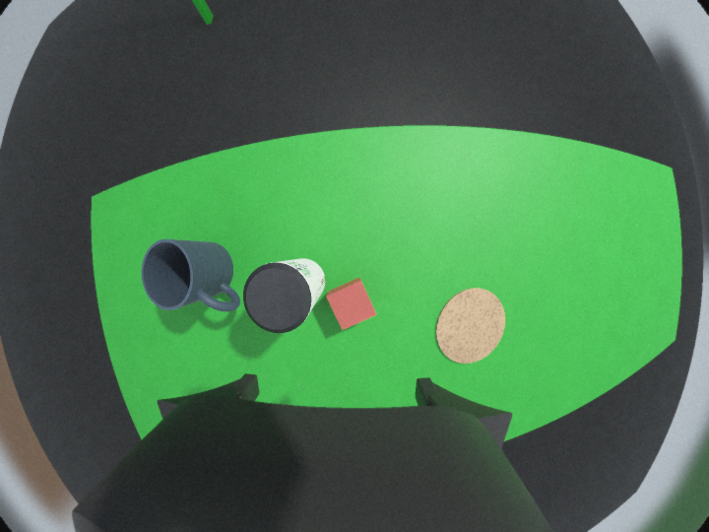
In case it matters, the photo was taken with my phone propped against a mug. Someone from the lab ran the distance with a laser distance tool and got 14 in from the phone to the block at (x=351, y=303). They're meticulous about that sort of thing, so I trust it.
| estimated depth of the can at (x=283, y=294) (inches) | 9.3 |
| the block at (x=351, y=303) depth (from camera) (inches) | 14 |
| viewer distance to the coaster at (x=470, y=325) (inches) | 16.1 |
